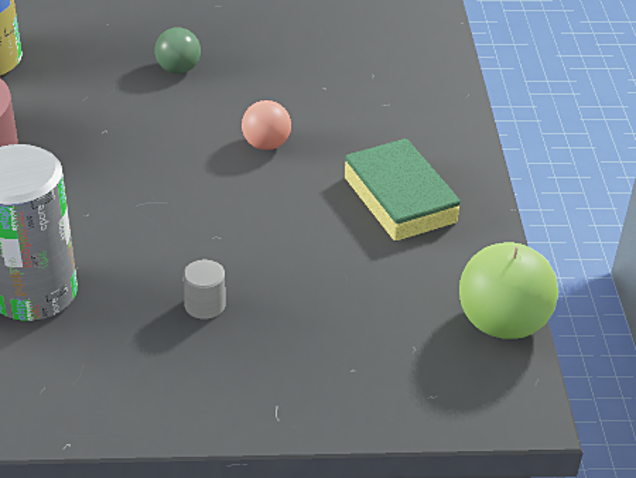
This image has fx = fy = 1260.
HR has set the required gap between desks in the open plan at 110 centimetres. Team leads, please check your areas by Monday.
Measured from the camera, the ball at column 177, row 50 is 115.8 centimetres away.
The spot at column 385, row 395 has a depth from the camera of 89.8 centimetres.
